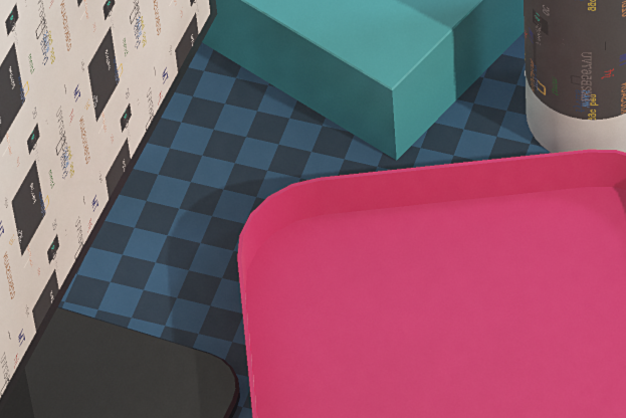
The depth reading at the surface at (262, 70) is 2.27m.
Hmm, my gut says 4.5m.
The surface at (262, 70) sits 2.27m from the camera.
